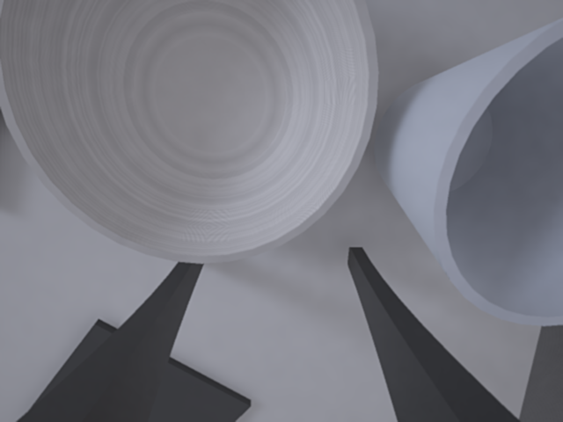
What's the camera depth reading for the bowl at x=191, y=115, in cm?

13.2 cm

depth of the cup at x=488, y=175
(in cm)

14.1 cm

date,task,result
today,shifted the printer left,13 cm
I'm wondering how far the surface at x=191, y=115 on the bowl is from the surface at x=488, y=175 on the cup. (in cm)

13.5 cm

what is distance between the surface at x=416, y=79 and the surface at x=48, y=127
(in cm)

14.4 cm

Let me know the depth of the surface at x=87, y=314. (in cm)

16.7 cm

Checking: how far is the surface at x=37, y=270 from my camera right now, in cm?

15.6 cm

